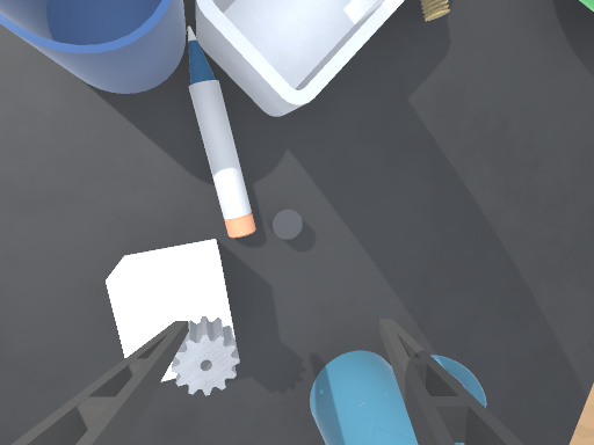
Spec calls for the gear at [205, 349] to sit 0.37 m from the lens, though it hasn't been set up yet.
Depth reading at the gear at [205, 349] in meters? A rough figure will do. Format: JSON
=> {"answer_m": 0.18}
